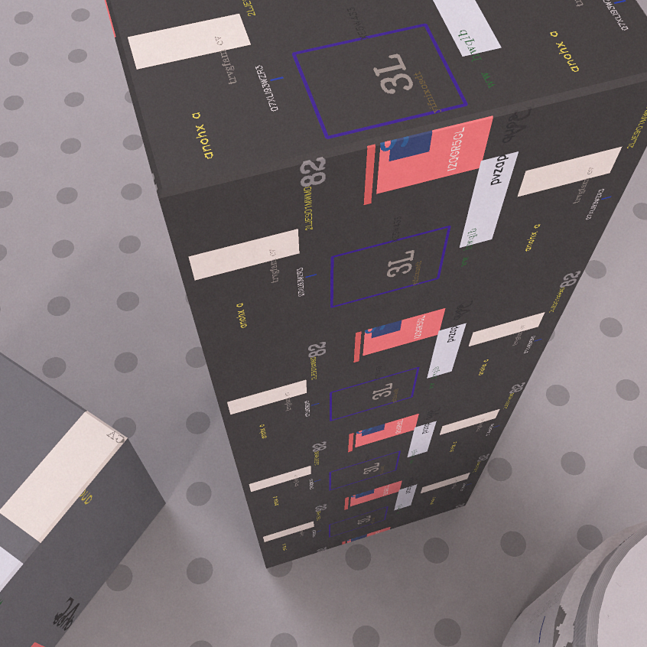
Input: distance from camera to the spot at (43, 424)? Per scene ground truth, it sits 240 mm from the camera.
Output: It's 240 mm.
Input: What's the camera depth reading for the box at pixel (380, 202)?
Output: It's 119 mm away.
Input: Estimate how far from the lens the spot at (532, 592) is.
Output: 280 mm.
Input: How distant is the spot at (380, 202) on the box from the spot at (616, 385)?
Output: 226 mm
